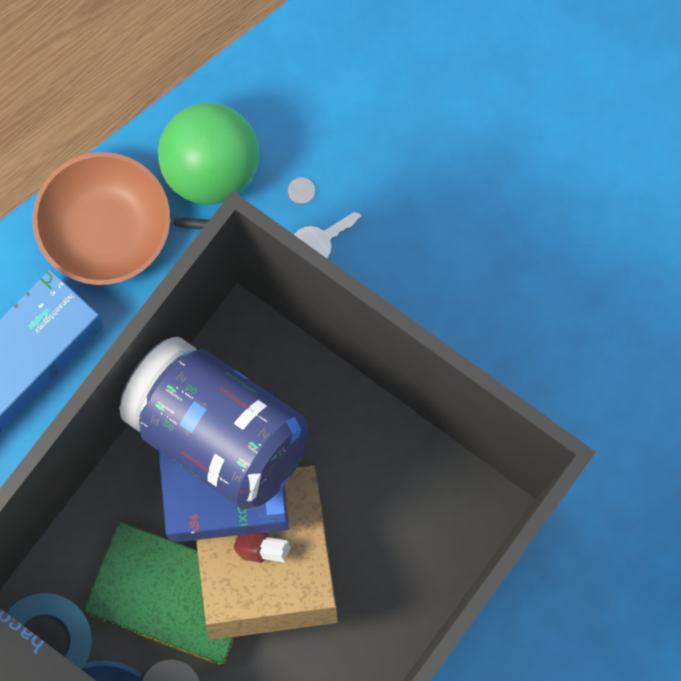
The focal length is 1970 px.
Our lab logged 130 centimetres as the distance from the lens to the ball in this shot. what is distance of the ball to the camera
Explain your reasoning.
Distance = 130.0 cm (as stated)
No estimate is needed, so the answer is 130.0 cm.
